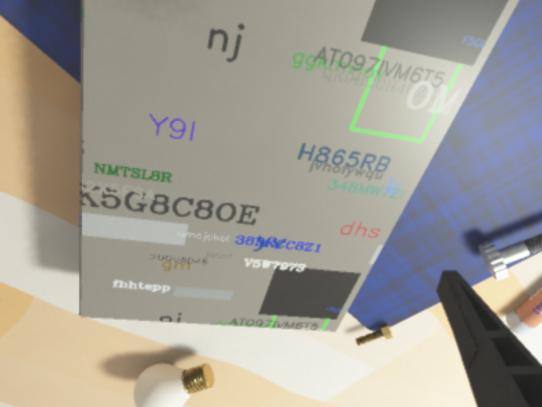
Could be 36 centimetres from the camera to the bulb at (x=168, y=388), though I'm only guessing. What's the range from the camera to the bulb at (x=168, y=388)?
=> Around 26 centimetres
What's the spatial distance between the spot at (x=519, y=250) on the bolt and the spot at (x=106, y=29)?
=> Around 20.7 centimetres
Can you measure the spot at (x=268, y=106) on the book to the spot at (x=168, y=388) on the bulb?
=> Around 18.2 centimetres
